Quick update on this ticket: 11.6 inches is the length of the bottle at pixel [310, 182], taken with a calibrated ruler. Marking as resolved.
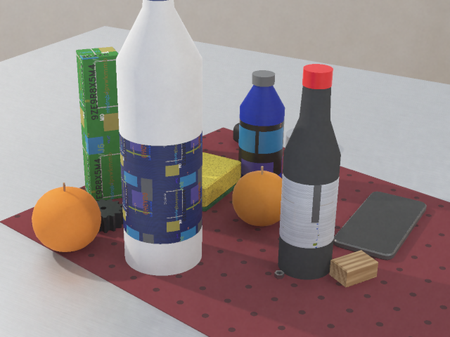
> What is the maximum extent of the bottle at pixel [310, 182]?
11.6 inches
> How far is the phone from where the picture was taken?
About 46.1 inches
